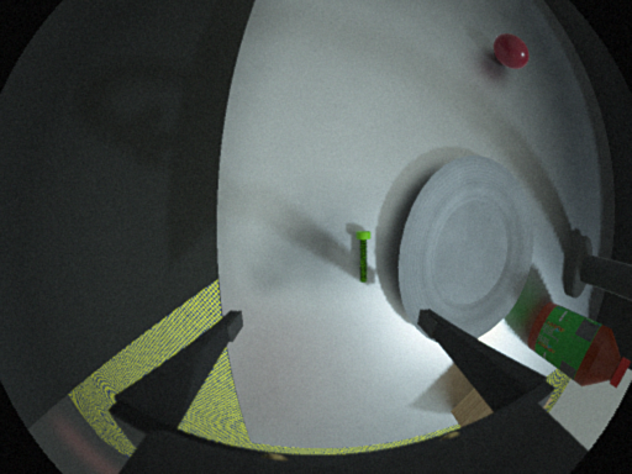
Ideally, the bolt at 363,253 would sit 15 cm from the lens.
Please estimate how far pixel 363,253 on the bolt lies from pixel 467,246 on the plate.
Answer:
8.4 cm
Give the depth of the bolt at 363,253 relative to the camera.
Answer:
13.2 cm
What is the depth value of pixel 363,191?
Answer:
13.4 cm
